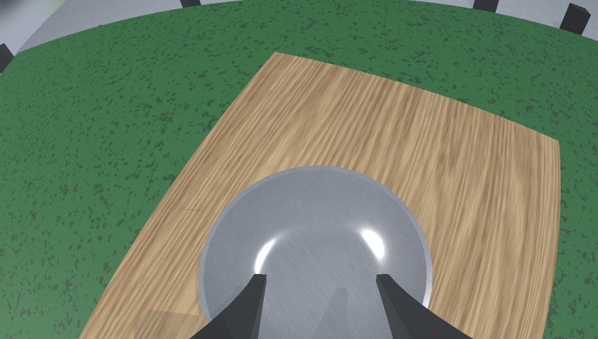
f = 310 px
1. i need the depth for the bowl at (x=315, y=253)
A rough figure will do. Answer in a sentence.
The depth is 17 centimeters.
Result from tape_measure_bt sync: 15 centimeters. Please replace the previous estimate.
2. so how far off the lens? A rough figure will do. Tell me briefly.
15 centimeters, as you mentioned.
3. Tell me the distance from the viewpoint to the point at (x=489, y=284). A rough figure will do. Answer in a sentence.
It's 13 centimeters away.
